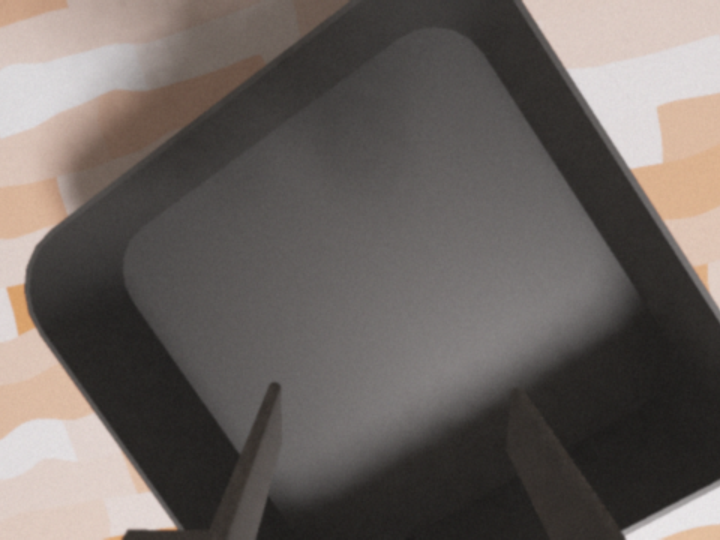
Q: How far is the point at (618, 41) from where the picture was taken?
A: Approximately 227 millimetres.
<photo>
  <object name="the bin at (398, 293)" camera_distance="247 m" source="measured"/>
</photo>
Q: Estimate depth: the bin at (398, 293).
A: About 247 millimetres, going by the photo. Is 247 m a typo?
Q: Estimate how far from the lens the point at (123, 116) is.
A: Roughly 253 millimetres from the viewpoint.
